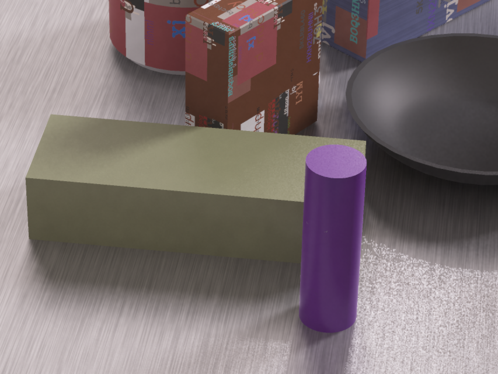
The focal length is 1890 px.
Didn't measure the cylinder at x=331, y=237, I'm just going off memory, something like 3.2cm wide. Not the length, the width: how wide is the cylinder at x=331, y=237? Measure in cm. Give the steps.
Distance from the camera ≈ 84.5 cm
Edges: (302, 237), (361, 239)
Size in pixels = √((361 - 302)² + (239 - 237)²) = 59 px
True size = distance from the camera × size in pixels / focal length = 84.5 × 59 / 1890 = 2.6 cm
